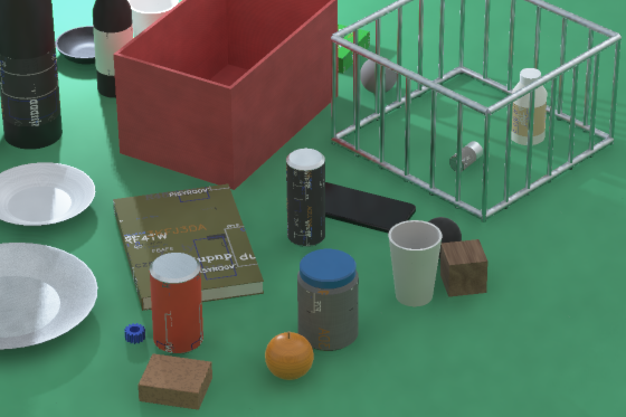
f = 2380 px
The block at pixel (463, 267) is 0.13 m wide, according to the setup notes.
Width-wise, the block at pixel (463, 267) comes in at 0.13 m.
